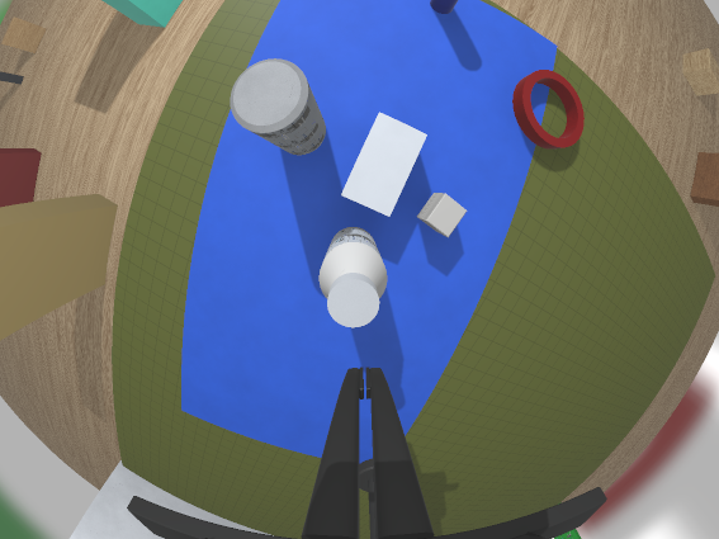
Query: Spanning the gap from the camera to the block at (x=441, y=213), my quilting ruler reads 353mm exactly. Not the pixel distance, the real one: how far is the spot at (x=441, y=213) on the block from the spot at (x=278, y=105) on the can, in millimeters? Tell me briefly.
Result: Straight line: 232mm.
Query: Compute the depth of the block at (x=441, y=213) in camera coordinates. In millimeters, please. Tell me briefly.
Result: That's 353mm.
